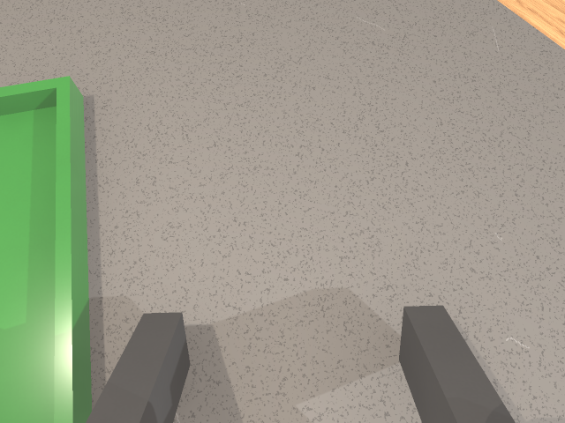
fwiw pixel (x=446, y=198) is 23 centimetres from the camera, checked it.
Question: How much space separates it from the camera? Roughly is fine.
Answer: 23 centimetres

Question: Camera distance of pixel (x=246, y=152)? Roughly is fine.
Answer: about 24 centimetres

